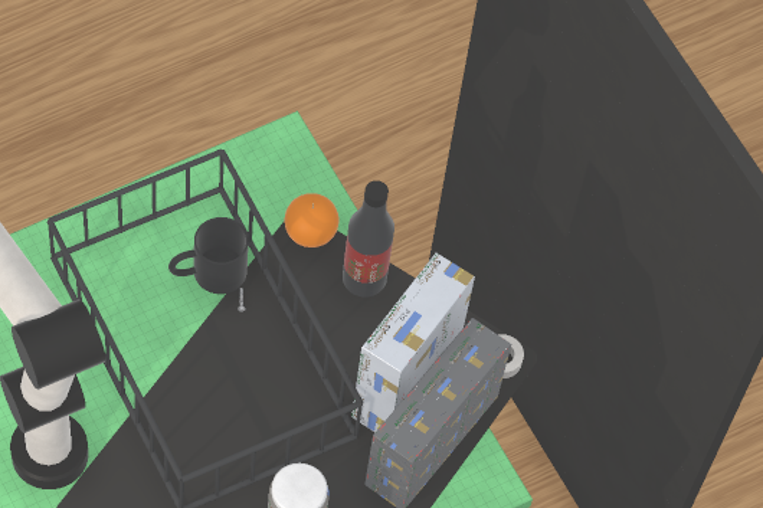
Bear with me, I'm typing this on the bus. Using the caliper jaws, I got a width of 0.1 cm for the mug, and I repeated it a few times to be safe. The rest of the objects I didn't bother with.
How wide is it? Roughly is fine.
0.1 cm can't be right. It looks like about 0.1 m.

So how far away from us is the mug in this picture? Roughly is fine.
3.4 m

